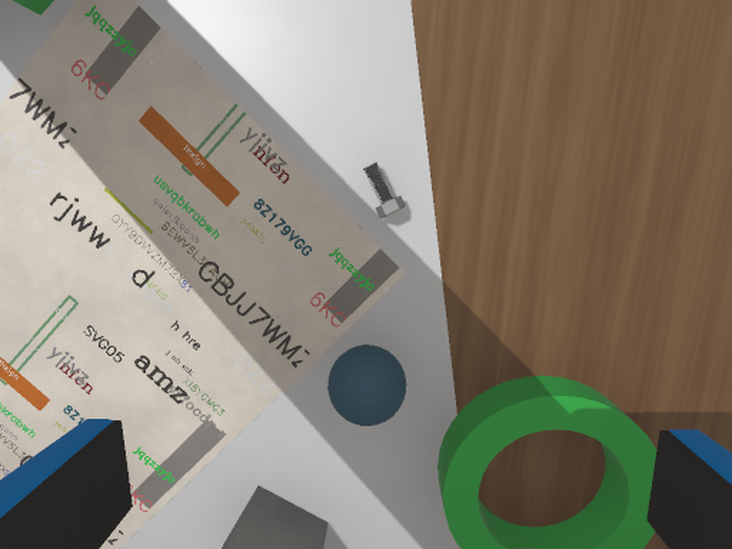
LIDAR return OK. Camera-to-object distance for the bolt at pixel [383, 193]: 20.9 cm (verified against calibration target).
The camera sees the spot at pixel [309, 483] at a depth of 24.9 cm.
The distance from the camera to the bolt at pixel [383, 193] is 20.9 cm.
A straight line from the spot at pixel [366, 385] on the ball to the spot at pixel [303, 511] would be 11.1 cm long.
